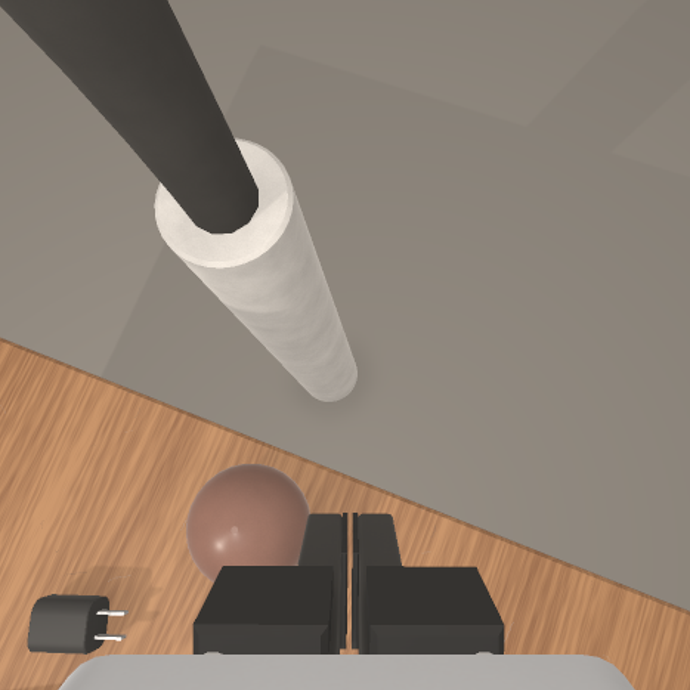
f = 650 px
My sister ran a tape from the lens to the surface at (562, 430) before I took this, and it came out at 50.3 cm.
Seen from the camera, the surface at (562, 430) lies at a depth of 50.3 cm.
